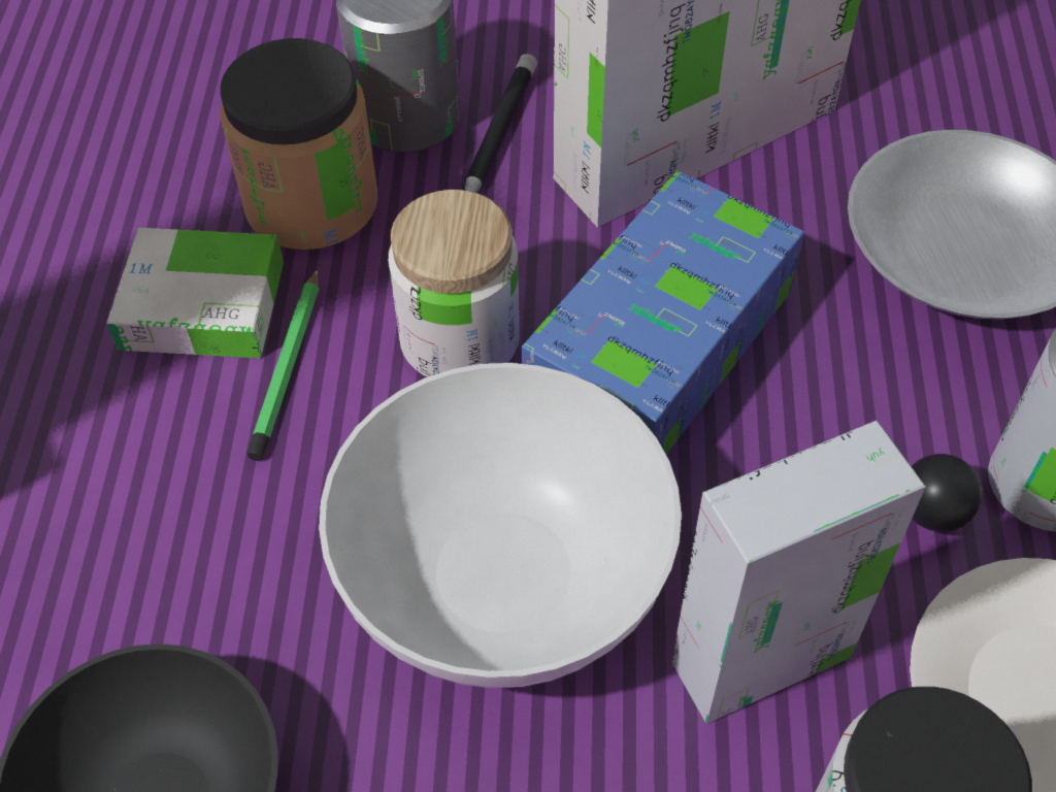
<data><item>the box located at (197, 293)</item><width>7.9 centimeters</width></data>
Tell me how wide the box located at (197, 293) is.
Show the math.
True span ≈ 7.9 cm (as stated)
Answer: 7.9 cm
